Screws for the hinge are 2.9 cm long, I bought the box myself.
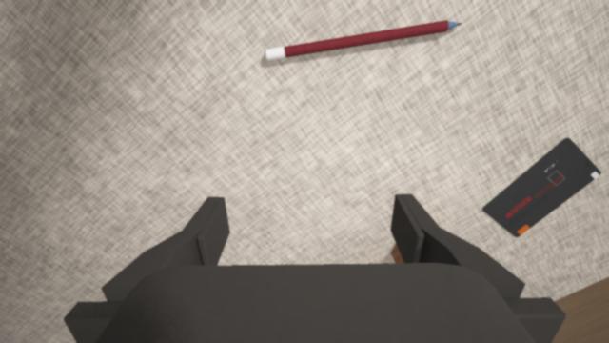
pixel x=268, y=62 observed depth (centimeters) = 20.1
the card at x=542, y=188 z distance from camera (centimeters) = 24.6
